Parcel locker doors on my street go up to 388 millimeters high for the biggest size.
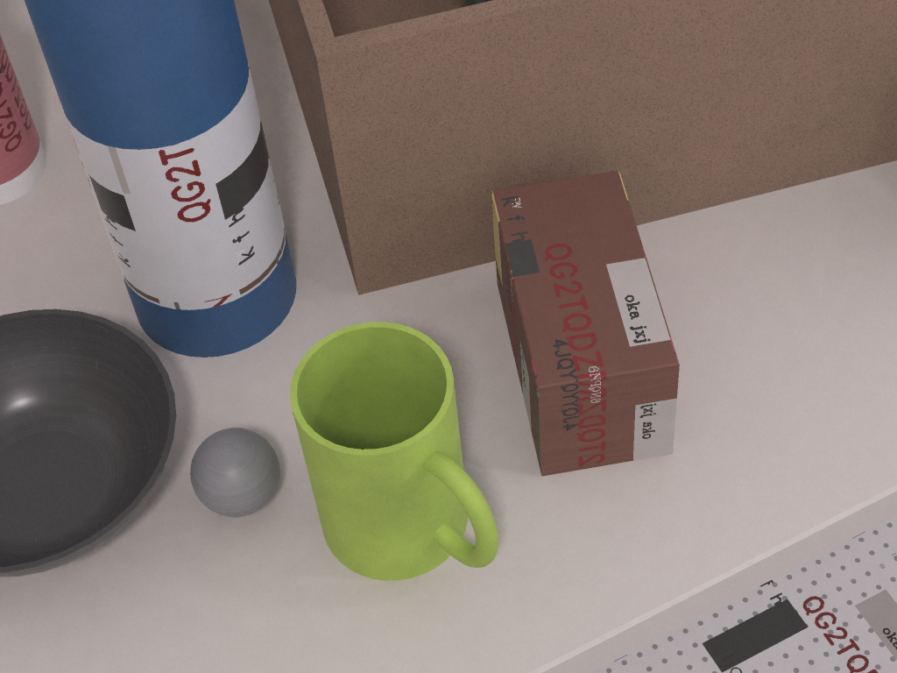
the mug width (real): 68 millimeters.
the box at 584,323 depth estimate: 743 millimeters.
